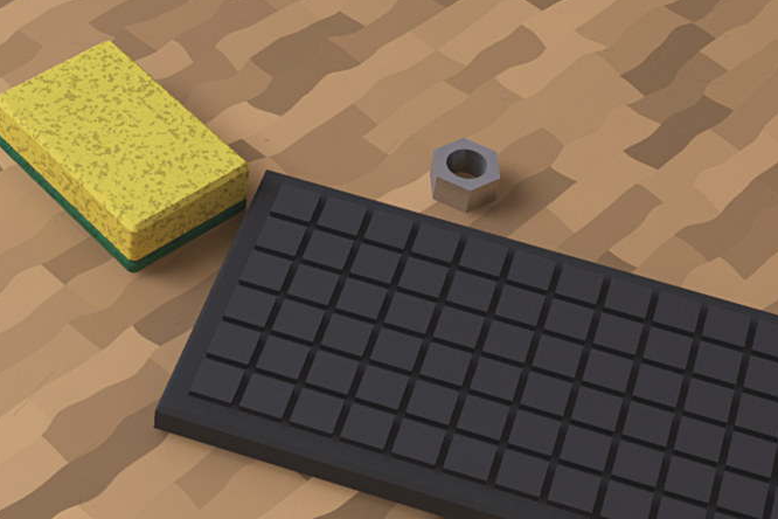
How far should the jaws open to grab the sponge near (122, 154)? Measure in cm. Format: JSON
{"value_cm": 6.3}

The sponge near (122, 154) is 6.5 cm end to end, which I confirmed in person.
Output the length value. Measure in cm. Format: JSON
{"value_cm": 6.5}

